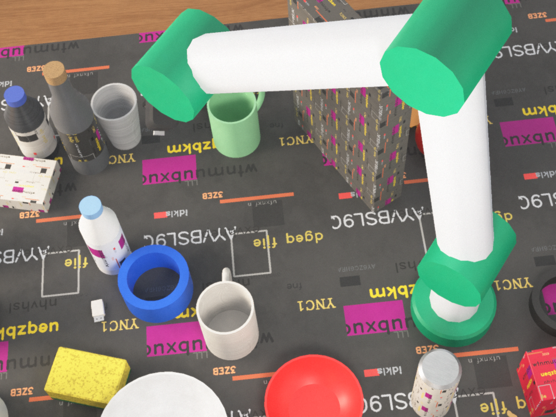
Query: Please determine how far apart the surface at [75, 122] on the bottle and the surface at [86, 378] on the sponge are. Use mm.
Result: 365 millimeters
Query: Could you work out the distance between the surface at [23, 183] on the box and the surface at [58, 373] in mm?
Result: 325 millimeters
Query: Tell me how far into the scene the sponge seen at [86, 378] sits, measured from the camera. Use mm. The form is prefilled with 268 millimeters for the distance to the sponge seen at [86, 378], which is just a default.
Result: 1270 millimeters
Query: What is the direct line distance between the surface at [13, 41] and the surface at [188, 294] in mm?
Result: 1355 millimeters
